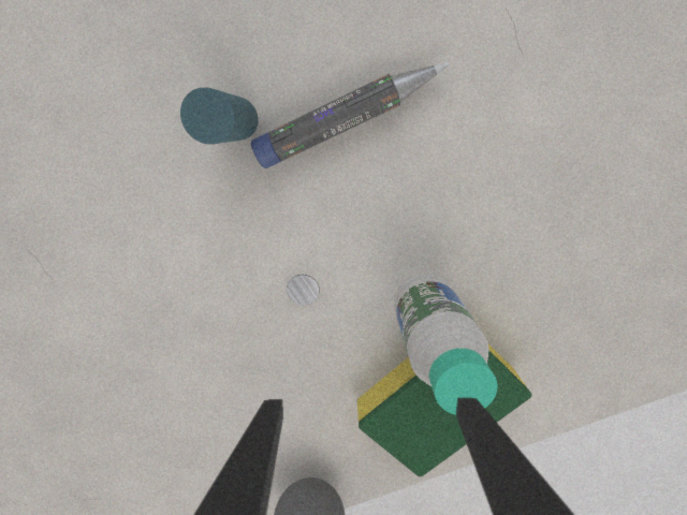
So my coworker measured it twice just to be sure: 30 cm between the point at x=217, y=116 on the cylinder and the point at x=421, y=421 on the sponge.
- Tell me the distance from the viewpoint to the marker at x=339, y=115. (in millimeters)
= 282
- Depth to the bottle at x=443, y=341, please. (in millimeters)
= 254
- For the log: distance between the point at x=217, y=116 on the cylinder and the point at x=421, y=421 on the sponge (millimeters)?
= 300
